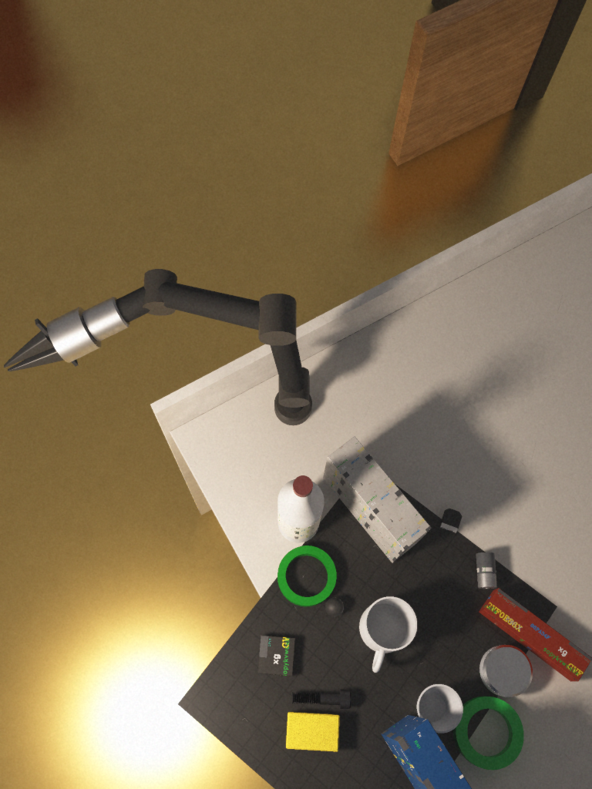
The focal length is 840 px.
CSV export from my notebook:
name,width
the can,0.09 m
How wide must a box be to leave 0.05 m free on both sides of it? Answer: 0.19 m
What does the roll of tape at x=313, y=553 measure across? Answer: roughly 0.11 m
